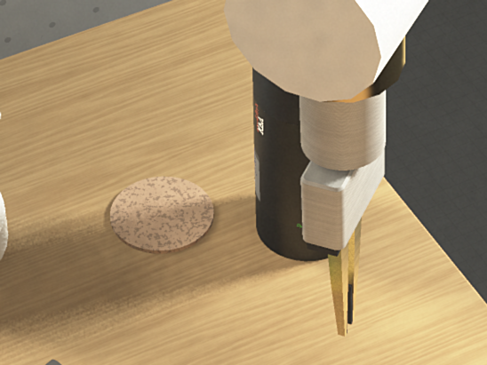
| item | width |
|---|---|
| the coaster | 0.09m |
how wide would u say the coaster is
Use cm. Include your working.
Actual span = 9.0 cm (as stated)
There's nothing to calculate: the width is 9.0 cm.
